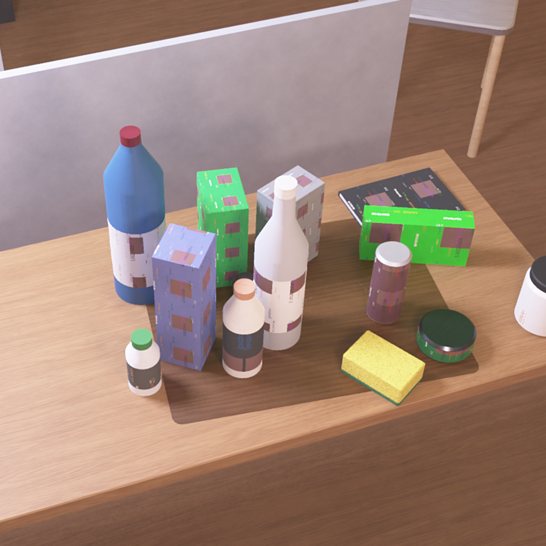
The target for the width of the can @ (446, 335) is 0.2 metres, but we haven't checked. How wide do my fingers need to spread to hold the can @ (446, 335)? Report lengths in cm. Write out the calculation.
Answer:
Distance from the camera: about 144.6 cm
Edges: (418, 328), (473, 342)
Apparent size = sqrt((473 - 418)^2 + (342 - 328)^2) = 57 px
Focal length: about 970 px
True size = distance from the camera * apparent size / focal length = 144.6 * 57 / 970 = 8.5 cm
